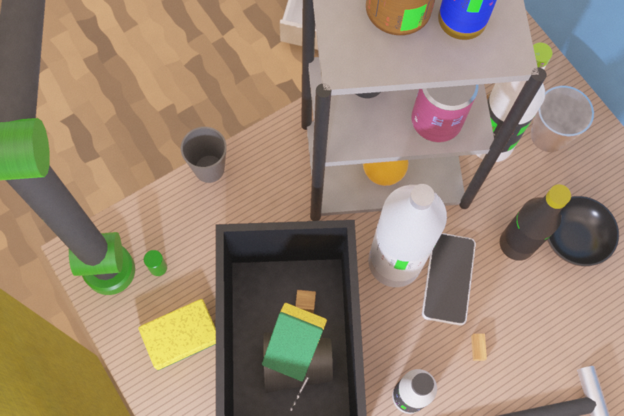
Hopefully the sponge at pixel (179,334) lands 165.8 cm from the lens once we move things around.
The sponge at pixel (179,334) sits 125.4 cm from the camera.
